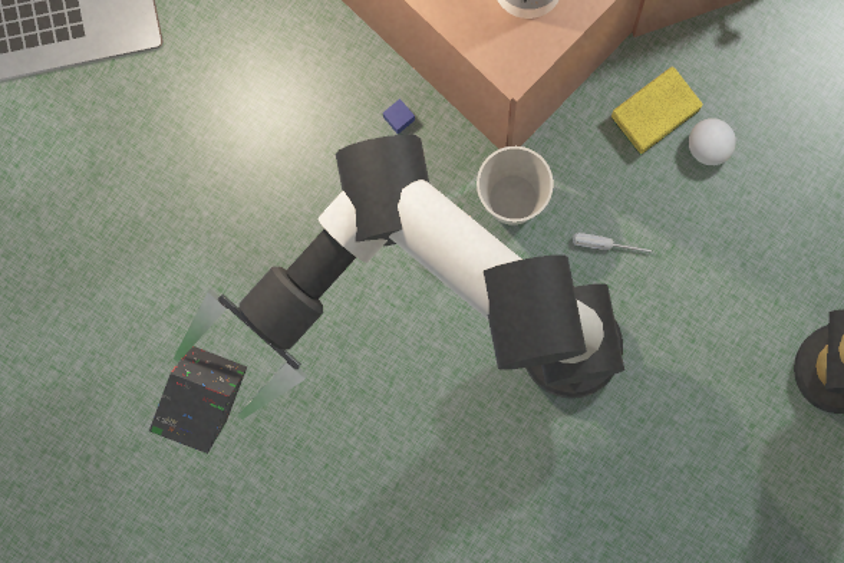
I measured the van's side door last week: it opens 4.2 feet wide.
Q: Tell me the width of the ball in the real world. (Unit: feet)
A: That'd be about 0.2 feet.
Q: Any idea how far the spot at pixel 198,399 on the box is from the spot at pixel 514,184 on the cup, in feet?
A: I'd say 1.9 feet.
